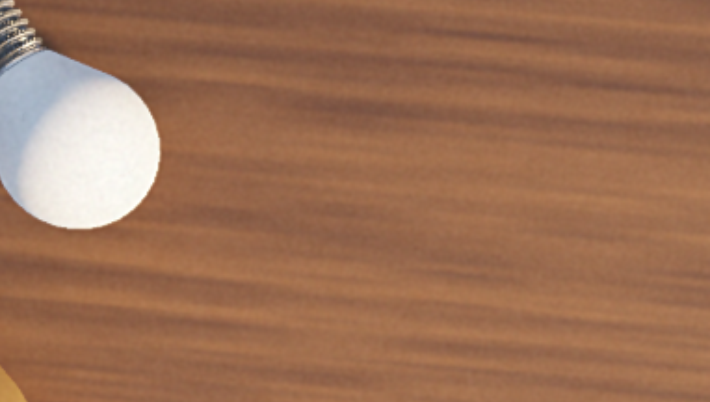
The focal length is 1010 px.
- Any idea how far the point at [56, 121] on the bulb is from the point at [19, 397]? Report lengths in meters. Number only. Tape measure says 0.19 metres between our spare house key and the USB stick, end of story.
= 0.071
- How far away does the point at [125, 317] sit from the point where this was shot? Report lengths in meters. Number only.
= 0.22
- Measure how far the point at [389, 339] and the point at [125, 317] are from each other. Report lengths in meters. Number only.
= 0.058
